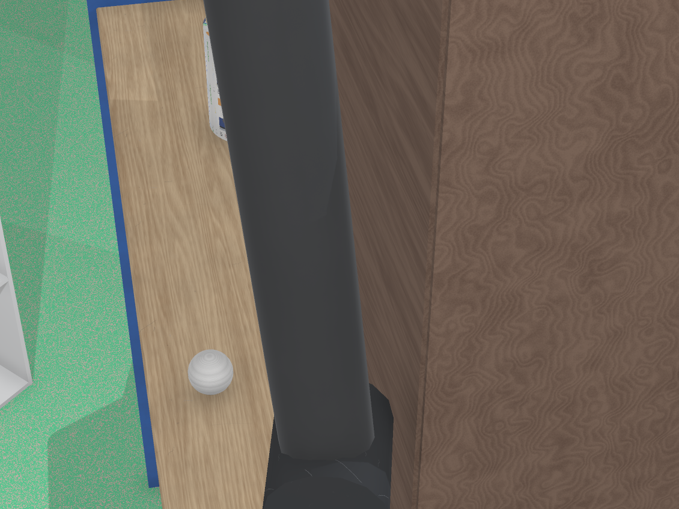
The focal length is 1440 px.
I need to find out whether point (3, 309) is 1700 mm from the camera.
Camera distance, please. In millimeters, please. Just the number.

2417

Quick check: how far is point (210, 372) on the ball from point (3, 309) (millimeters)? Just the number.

1260

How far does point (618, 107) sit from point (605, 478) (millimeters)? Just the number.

351

